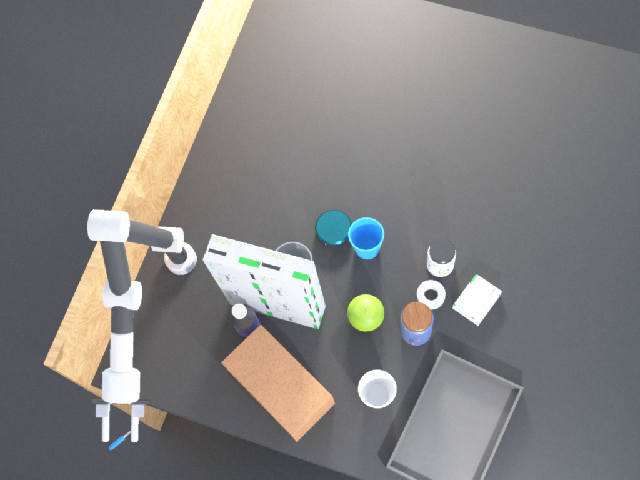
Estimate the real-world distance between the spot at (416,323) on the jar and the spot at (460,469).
I get 0.32 m.

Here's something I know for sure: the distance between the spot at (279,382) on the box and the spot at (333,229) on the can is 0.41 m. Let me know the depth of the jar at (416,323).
The camera is 2.06 m from the jar at (416,323).

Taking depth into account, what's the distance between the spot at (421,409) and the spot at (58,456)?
Straight line: 1.31 m.

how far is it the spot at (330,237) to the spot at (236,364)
Straight line: 0.39 m.

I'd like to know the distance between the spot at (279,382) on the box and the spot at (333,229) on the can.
Based on your figure, 0.41 m.

